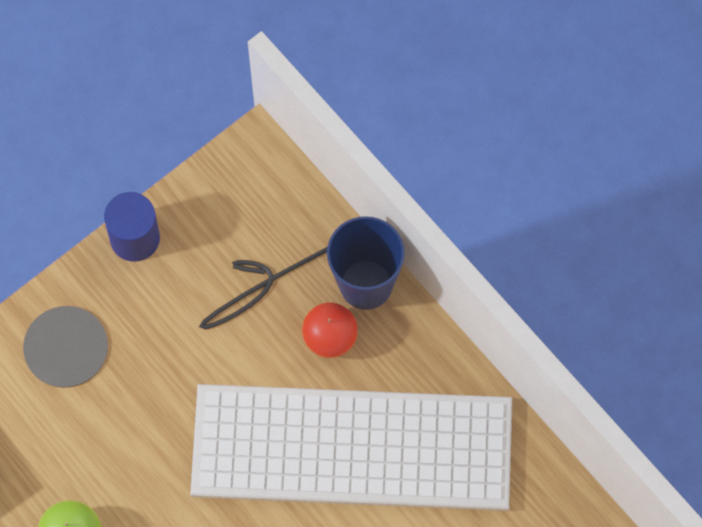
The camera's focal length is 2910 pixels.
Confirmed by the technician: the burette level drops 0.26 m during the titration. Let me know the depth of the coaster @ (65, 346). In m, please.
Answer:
Roughly 3.35 m
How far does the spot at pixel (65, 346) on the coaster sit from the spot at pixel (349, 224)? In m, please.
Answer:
Roughly 0.36 m
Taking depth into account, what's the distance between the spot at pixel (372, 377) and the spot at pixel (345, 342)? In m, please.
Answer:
Roughly 0.06 m
